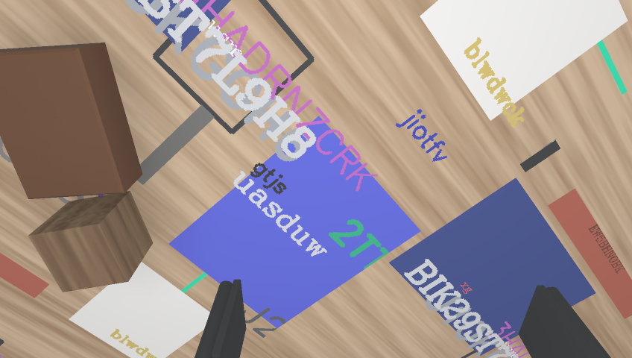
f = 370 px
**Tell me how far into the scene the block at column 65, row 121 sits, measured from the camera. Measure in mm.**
150

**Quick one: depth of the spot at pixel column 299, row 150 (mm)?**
182

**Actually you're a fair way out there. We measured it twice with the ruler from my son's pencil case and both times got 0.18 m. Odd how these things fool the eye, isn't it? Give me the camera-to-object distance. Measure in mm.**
180

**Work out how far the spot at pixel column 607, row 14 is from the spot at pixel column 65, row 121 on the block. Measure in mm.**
231

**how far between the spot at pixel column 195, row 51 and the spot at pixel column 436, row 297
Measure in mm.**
189

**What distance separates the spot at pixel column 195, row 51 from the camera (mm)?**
159

